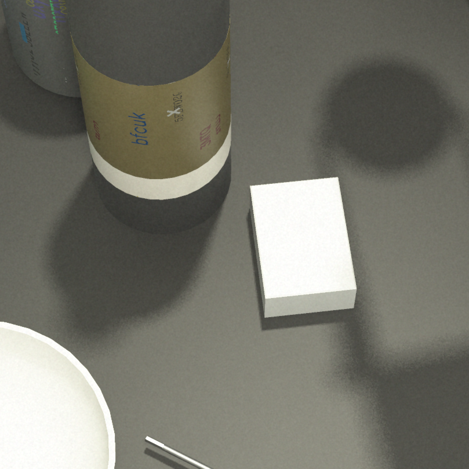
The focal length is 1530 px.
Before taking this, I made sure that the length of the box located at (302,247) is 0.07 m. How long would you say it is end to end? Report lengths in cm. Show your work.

Actual size = 7.0 cm (from the question)
There's nothing to calculate: the length is 7.0 cm.
